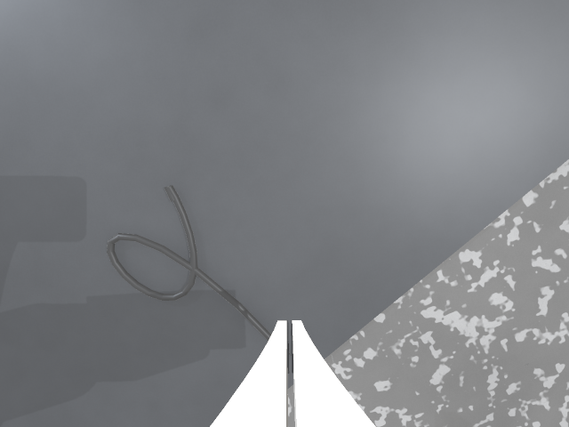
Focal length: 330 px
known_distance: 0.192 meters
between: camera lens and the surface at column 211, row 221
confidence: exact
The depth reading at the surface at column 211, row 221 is 0.192 meters.
